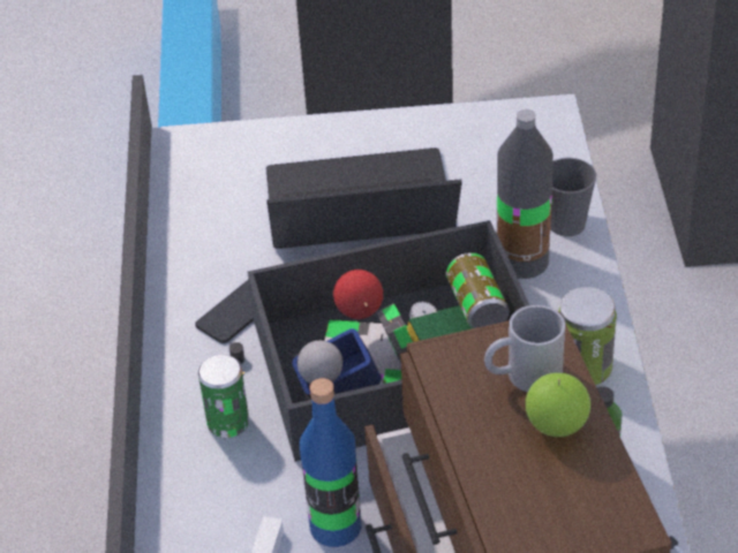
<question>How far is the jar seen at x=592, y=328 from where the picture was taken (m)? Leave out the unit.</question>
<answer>2.48</answer>
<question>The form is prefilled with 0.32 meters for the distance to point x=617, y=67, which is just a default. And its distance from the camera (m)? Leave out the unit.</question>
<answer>4.45</answer>
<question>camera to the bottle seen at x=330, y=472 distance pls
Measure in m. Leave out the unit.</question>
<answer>2.26</answer>
